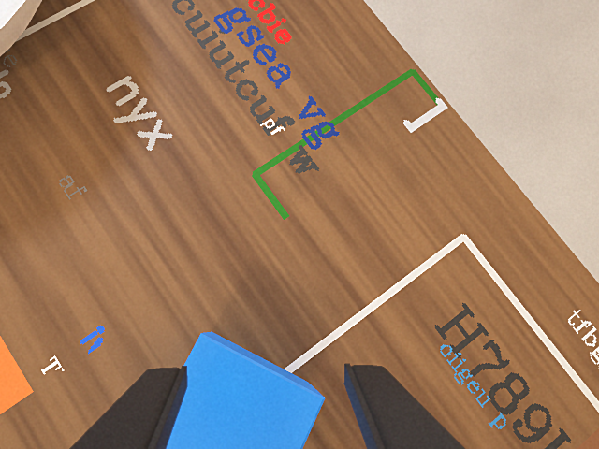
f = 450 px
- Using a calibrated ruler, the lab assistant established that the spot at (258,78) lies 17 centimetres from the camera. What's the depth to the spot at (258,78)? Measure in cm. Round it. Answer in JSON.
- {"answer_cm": 17}
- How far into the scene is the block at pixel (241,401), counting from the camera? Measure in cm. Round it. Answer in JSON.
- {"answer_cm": 11}
